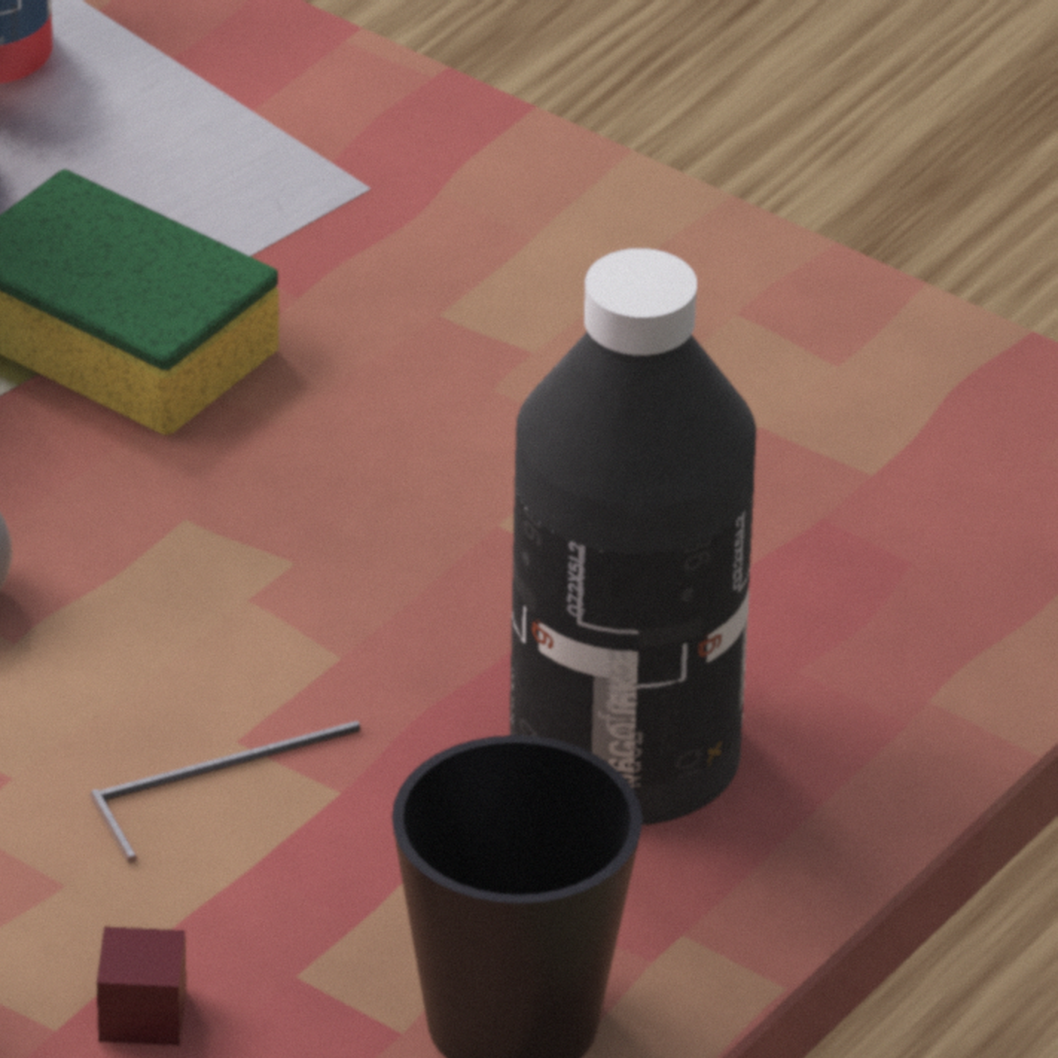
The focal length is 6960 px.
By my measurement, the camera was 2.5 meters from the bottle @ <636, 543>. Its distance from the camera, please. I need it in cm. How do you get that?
Depth = 250.0 cm (as stated)
No estimate is needed, so the answer is 250.0 cm.
